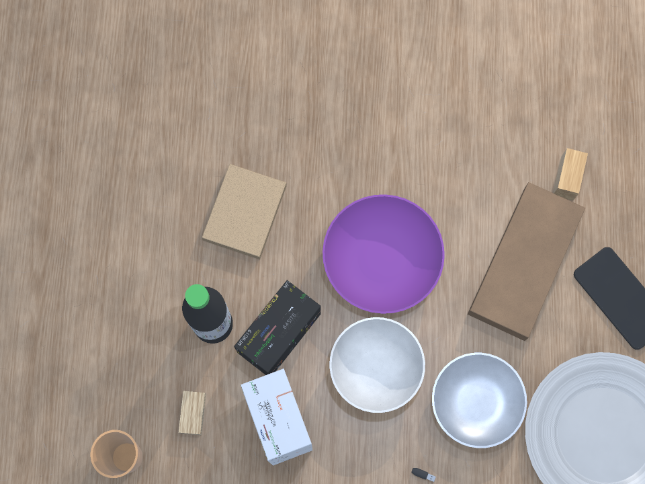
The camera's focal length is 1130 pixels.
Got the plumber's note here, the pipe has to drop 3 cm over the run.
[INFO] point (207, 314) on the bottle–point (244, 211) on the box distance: 24 cm
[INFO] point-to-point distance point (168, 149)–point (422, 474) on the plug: 63 cm
